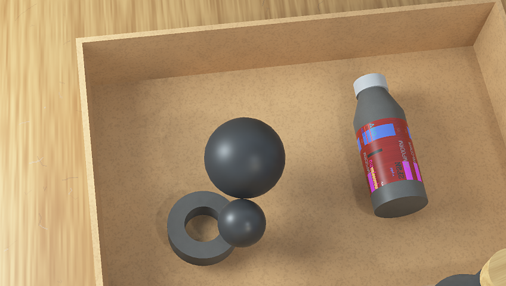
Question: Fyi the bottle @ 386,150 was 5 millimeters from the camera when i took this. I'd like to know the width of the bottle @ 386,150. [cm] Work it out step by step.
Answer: 5 millimeters can't be right, so I'll go by the picture.
Depth: about 75.9 cm
Edges: (359, 151), (411, 138)
Apparent size = sqrt((411 - 359)^2 + (151 - 138)^2) = 54 px
Focal length: about 870 px
Actual size = depth * apparent size / focal length = 75.9 * 54 / 870 = 4.7 cm
